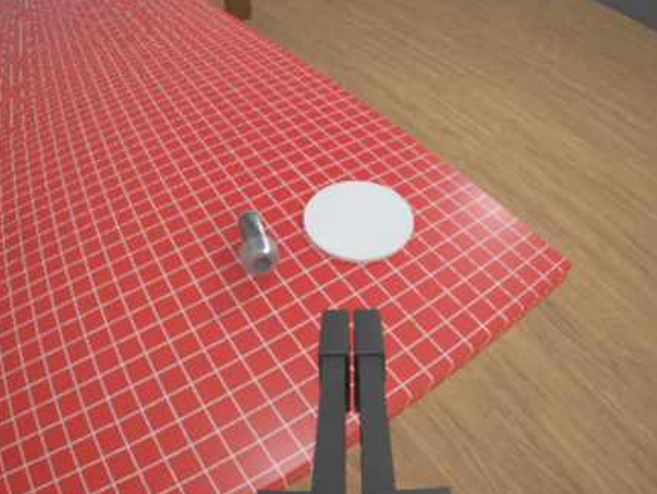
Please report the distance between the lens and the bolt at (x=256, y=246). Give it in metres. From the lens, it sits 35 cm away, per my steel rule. 0.35 m
